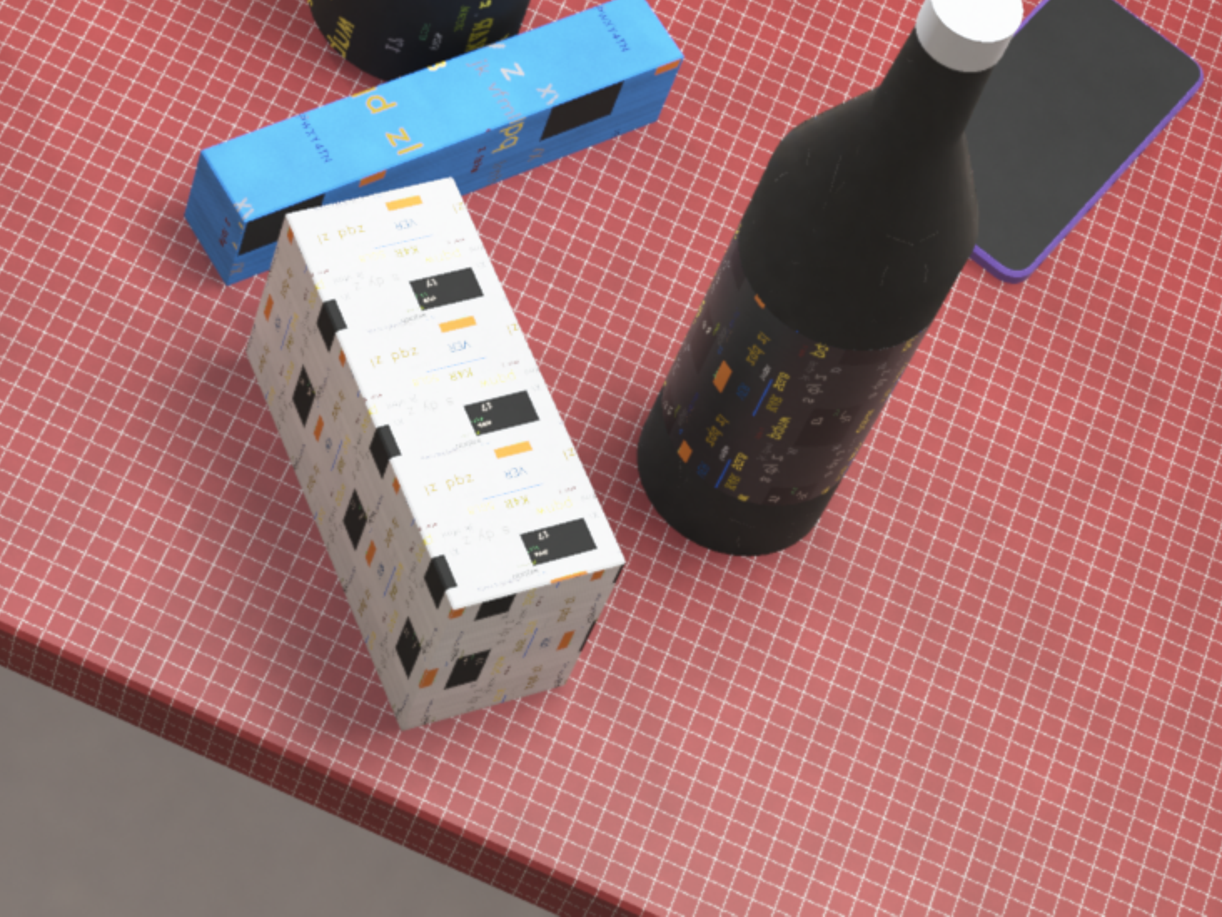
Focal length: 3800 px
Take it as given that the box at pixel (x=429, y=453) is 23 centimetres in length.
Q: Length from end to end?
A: It's 23 centimetres, as stated.
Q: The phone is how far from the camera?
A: 190 centimetres.
